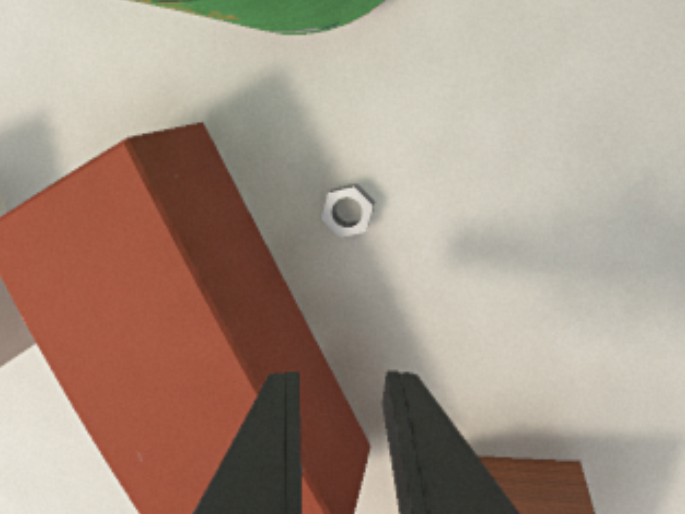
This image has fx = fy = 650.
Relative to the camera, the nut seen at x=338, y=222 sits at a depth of 0.136 m.
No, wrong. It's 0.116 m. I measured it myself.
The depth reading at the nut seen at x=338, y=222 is 0.116 m.
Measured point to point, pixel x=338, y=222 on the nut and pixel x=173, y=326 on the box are 0.037 m apart.
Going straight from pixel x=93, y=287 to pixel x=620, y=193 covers 0.091 m.
